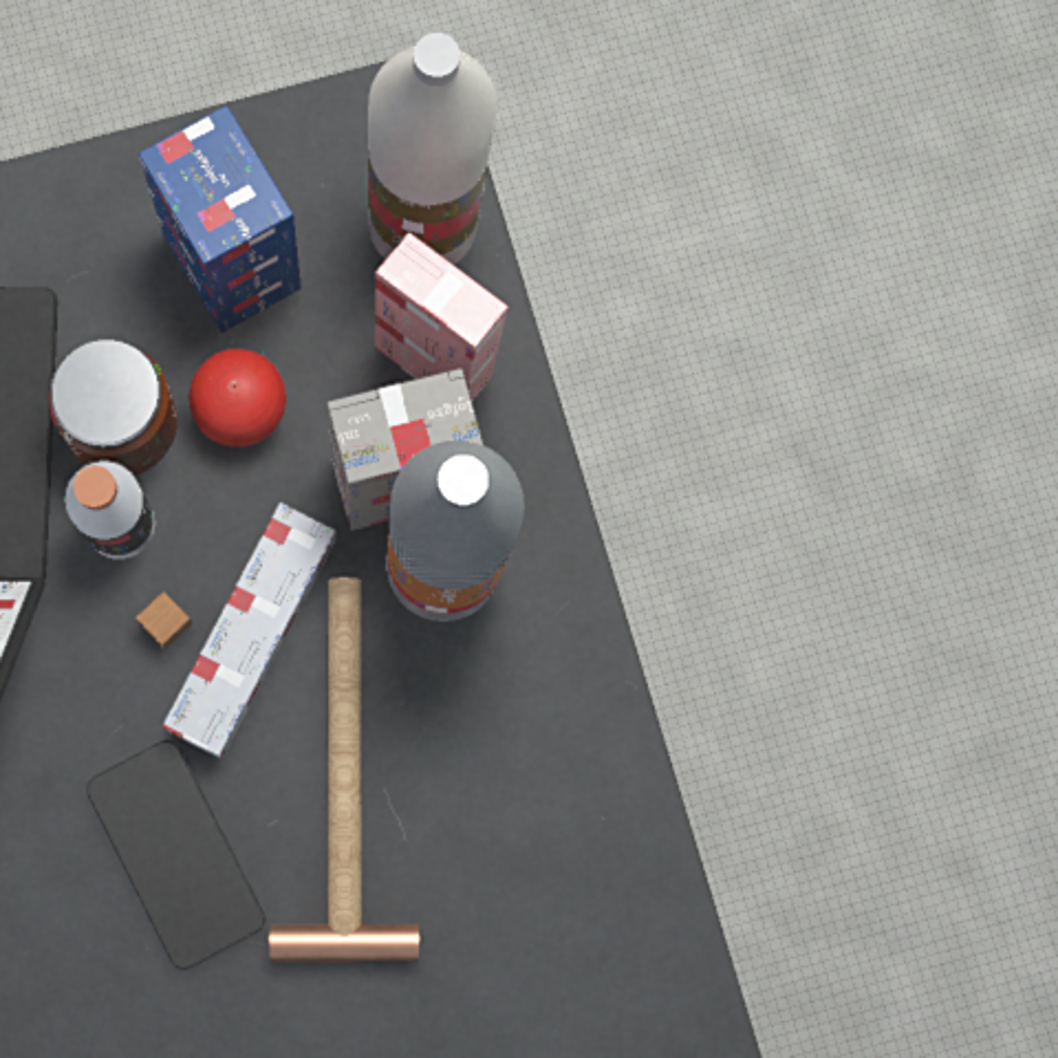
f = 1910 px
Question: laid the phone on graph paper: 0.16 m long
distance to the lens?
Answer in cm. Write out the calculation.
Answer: True span ≈ 16.0 cm (as stated)
Edge pixels: (126, 758), (223, 949)
Apparent span = sqrt((223 - 126)^2 + (949 - 758)^2) = 214 px
Distance from the camera = focal length * true span / apparent span = 1910 * 16.0 / 214 = 142.8 cm
